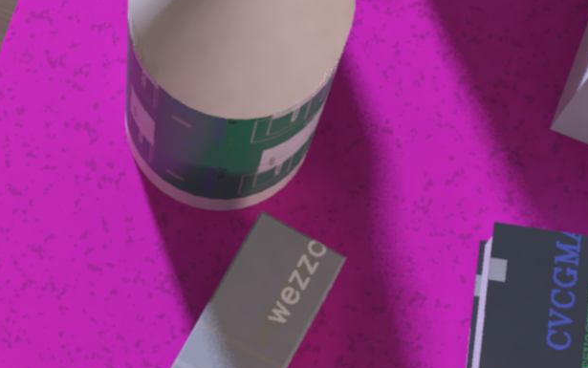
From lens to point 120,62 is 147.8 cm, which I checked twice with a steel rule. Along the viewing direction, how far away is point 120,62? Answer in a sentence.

Point 120,62 is at a depth of 147.8 cm.

